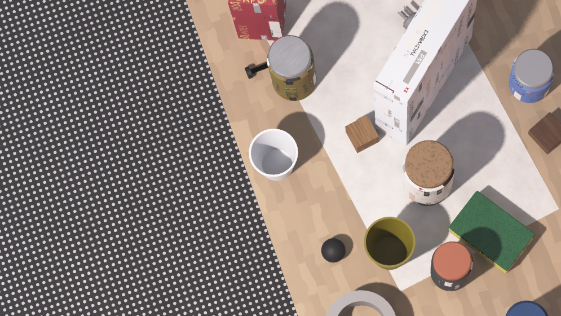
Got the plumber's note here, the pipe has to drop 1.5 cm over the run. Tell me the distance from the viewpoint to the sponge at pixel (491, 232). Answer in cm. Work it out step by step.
Real span ≈ 7.6 cm
Endpoints: (476, 252), (506, 212)
Apparent span = √((506 − 476)² + (252 − 212)²) = 50 px
Focal length ≈ 1870 px
Depth = focal length × real span / apparent span = 1870 × 7.6 / 50 = 284.2 cm
